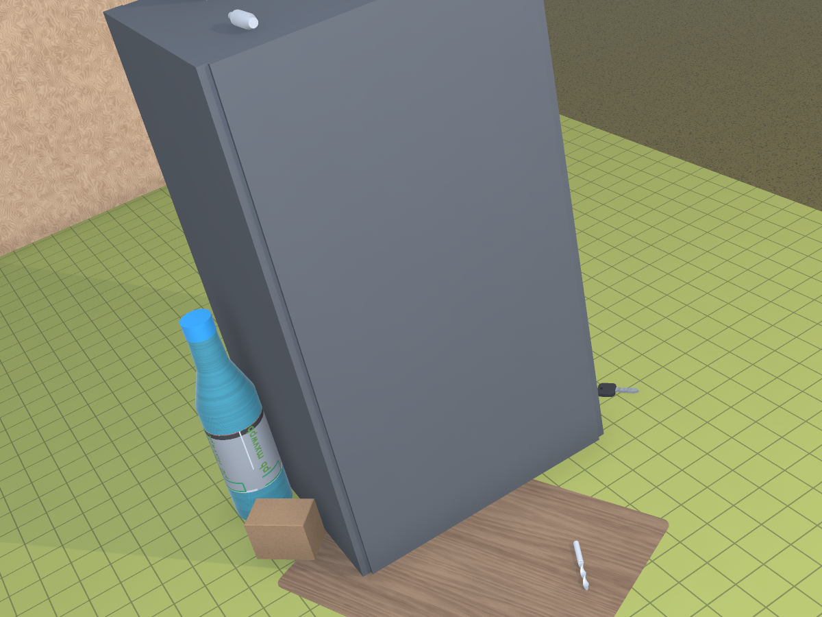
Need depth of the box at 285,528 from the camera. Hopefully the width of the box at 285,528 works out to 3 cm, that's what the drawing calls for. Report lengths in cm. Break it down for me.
Real size ≈ 7.6 cm
Opposite edges: (245, 529), (324, 529)
Apparent size = 324 − 245 = 79 px
Focal length ≈ 1070 px
Depth = focal length × real size ÷ apparent size = 1070 × 7.6 ÷ 79 = 102.9 cm
